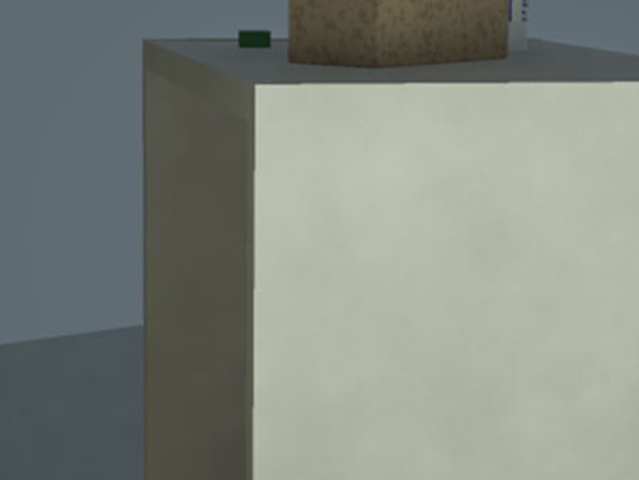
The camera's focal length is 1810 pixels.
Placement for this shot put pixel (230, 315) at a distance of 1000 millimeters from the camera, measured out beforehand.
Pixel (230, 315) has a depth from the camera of 1000 millimeters.
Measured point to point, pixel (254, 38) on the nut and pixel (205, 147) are 95 millimeters apart.
